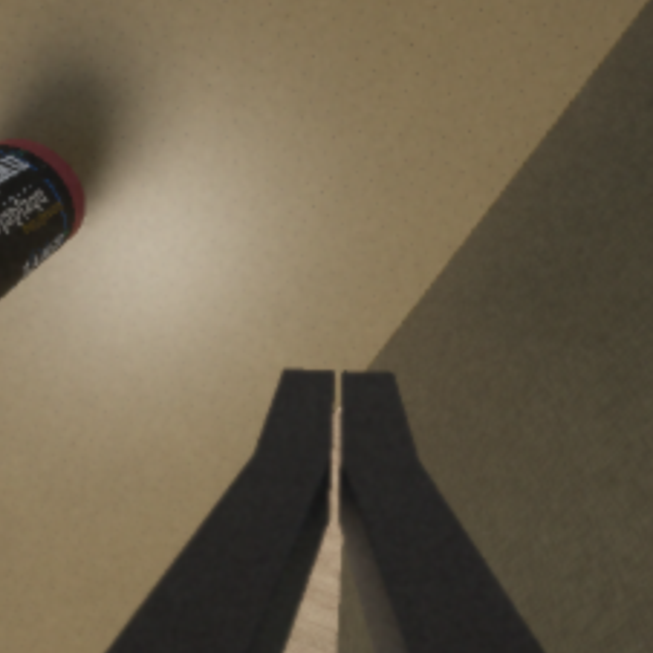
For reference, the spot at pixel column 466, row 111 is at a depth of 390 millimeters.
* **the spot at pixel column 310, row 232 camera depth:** 444 millimeters.
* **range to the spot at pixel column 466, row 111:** 390 millimeters.
